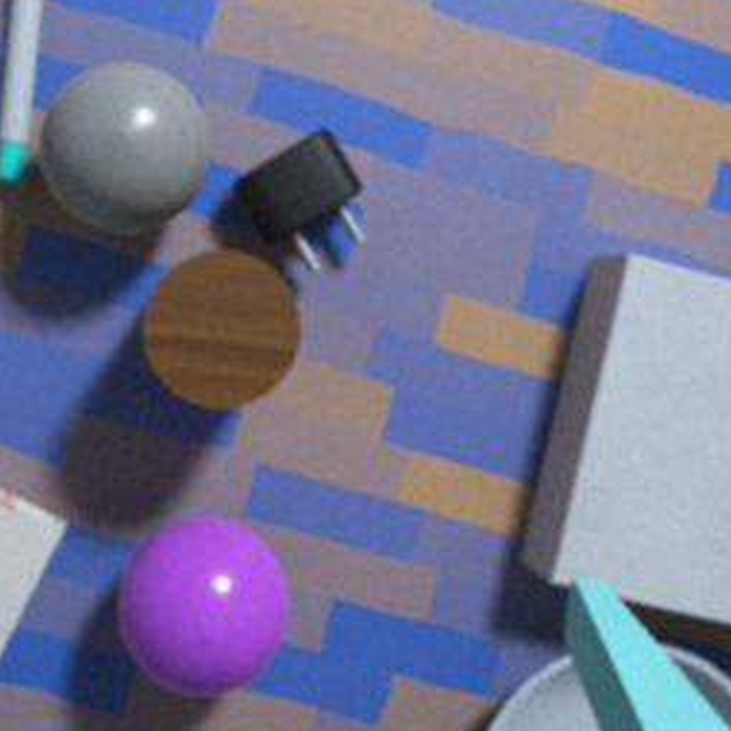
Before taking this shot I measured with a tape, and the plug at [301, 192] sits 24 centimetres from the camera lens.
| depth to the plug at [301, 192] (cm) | 24 |
